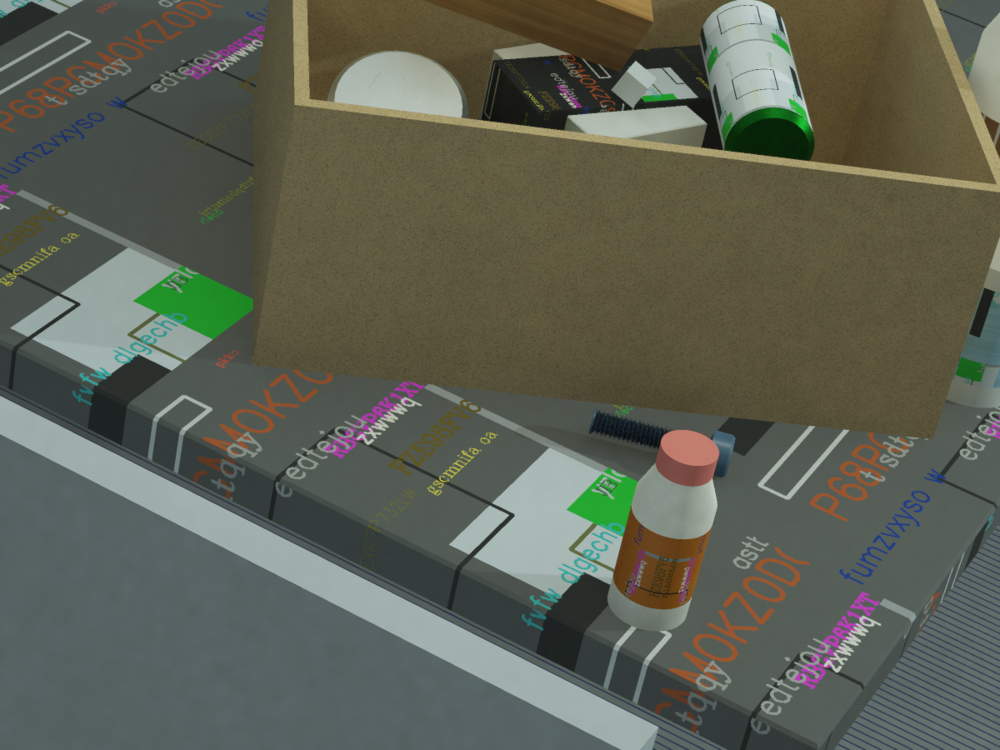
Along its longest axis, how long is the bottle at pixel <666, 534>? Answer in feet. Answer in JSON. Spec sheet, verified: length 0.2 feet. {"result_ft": 0.2}
